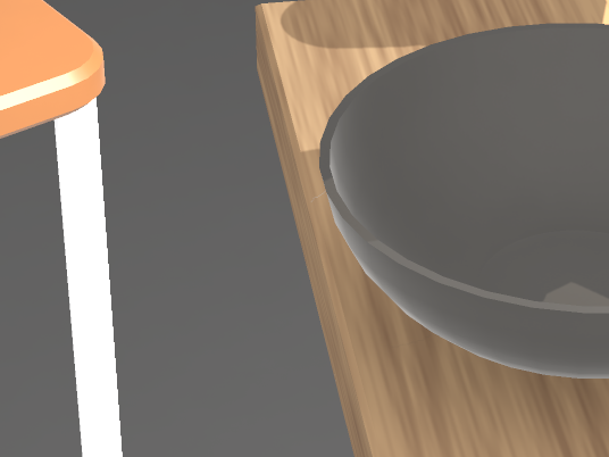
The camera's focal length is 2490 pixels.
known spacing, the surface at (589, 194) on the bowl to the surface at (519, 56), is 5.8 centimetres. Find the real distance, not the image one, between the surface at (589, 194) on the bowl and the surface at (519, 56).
5.8 centimetres
